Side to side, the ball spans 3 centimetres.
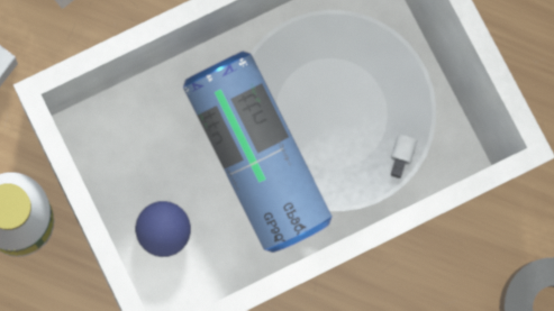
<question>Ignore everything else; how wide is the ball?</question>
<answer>3 centimetres.</answer>
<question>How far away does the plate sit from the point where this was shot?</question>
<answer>103 centimetres.</answer>
